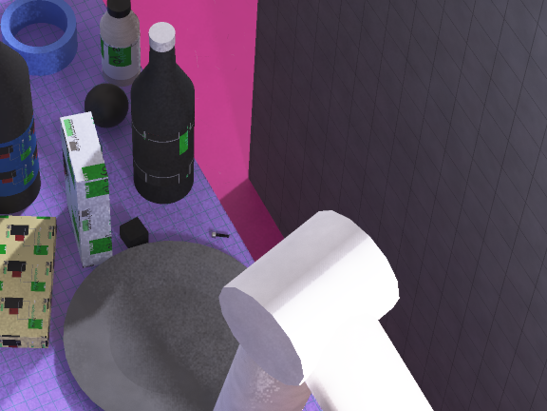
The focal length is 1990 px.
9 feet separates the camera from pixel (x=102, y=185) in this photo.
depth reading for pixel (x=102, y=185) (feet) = 9
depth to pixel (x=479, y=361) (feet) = 11
